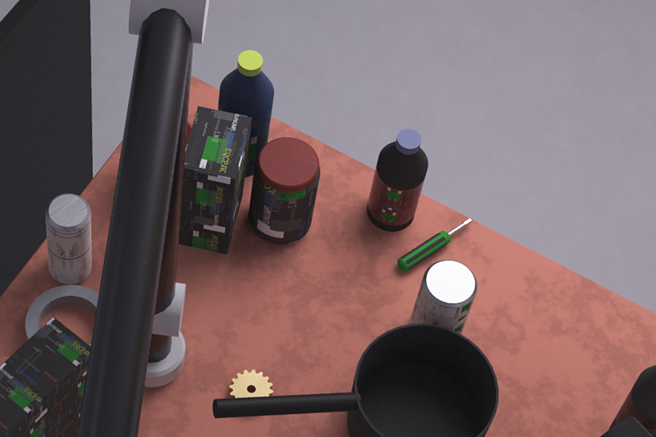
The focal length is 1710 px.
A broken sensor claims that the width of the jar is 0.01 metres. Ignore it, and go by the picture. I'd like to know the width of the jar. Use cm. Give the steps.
Depth ≈ 210.1 cm
Endpoints: (252, 184), (316, 196)
Apparent size = sqrt((316 - 252)^2 + (196 - 184)^2) = 65 px
Real size = depth * apparent size / focal length = 210.1 * 65 / 1710 = 8.0 cm
